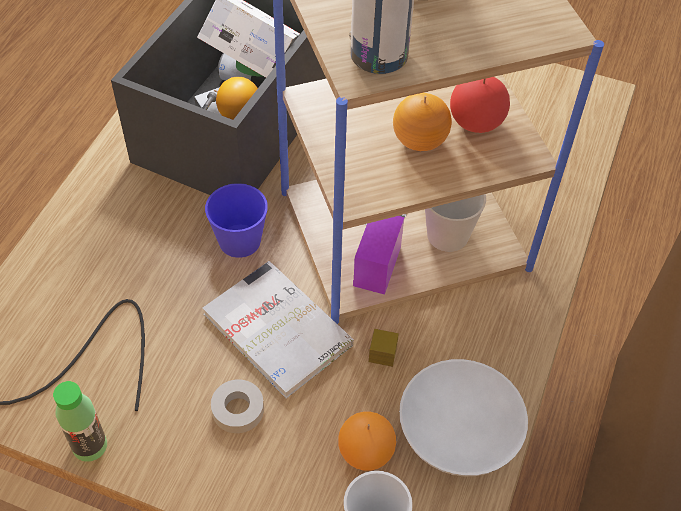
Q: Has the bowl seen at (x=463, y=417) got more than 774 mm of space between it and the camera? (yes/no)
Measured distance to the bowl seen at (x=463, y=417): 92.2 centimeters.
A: Yes.
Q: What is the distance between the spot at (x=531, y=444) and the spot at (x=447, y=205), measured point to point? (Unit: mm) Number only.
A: 668
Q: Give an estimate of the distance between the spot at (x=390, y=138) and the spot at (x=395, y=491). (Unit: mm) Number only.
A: 331
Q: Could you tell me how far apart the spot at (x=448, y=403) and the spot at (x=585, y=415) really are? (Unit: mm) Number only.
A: 743
